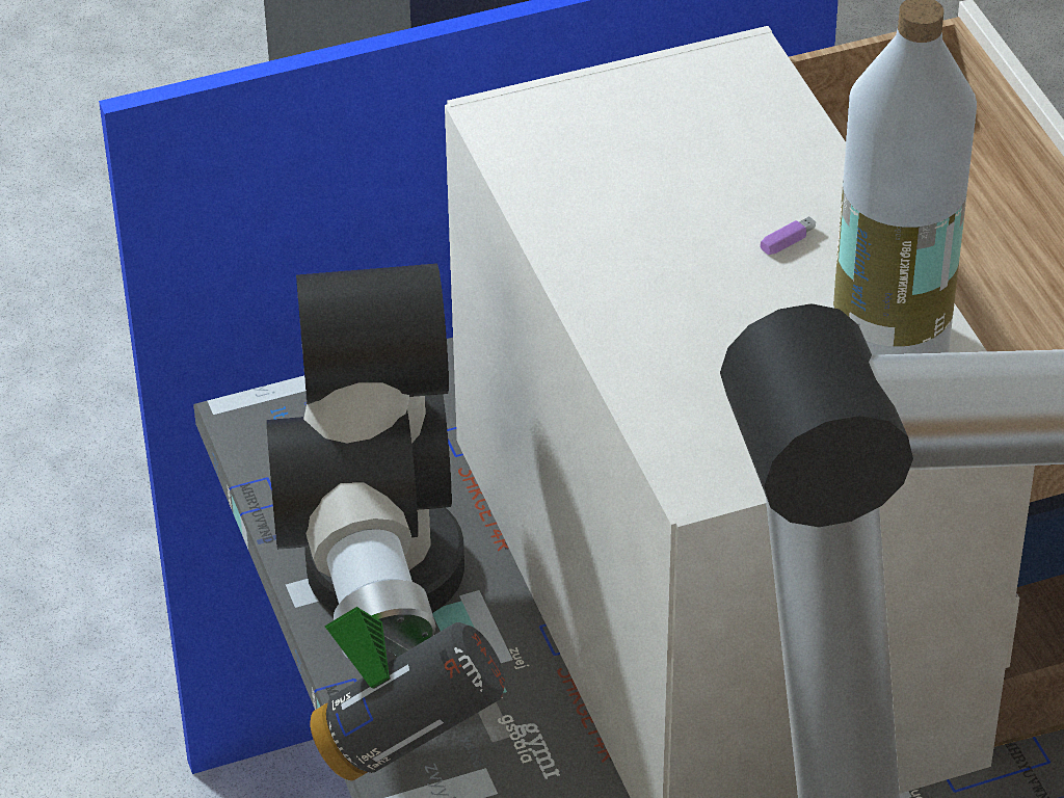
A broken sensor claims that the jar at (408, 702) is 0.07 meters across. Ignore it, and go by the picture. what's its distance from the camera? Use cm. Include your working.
Actual size ~ 6.1 cm
Endpoints: (388, 670), (429, 740)
Apparent size = sqrt((429 - 388)**2 + (740 - 670)**2) = 81 px
Focal length ~ 3170 px
Distance = focal length * actual size / apparent size = 3170 * 6.1 / 81 = 238.7 cm
